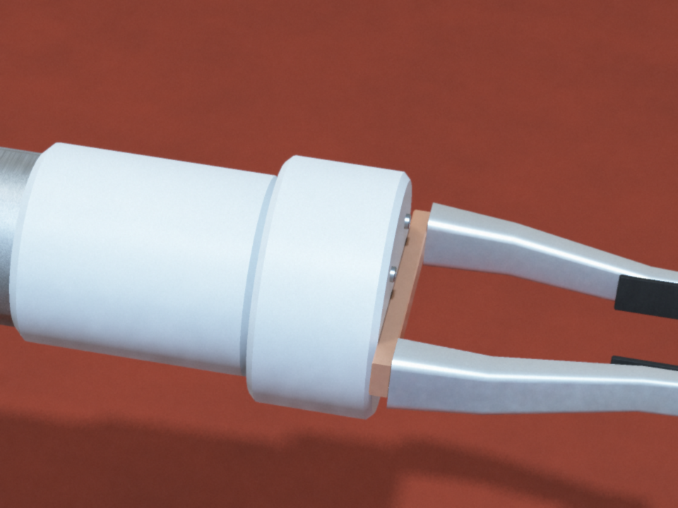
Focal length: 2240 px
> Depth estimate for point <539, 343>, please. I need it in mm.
1027 millimeters.
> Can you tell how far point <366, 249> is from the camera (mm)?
662 millimeters.
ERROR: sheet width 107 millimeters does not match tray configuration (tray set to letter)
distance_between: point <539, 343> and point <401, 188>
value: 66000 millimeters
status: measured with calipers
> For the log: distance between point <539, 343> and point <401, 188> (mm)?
I think there's been a mix-up: it looks like 360 millimeters, not 66000 millimeters.
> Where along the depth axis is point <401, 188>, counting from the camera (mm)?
680 millimeters.
